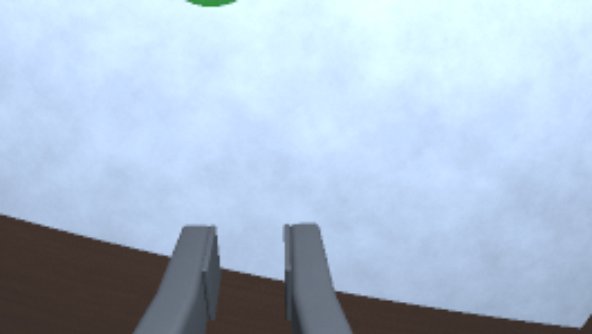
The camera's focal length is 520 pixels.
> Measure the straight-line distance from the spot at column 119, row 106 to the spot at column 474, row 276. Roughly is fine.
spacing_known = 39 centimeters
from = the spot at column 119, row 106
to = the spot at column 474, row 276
39 centimeters
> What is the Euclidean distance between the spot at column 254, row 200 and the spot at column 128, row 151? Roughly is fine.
12 centimeters
